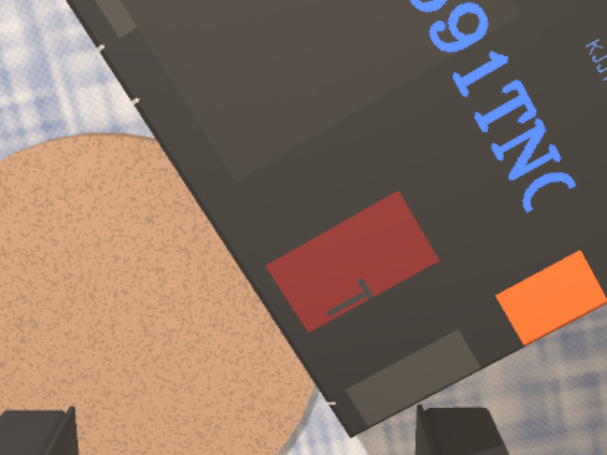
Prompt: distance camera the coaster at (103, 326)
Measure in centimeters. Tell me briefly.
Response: 17.2 cm, roughly.

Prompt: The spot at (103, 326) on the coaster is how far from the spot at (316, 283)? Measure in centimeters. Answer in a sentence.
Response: I'd say 9.6 cm.

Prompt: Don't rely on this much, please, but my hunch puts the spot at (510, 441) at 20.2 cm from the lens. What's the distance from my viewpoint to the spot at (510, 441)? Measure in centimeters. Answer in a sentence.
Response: It's about 18.5 cm away.

